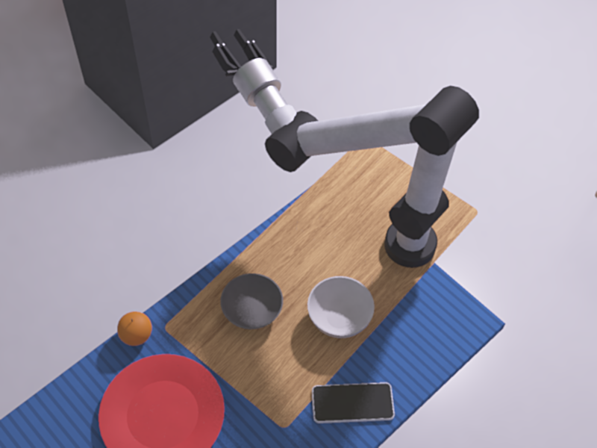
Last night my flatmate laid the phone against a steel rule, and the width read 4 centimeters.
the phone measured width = 4 centimeters
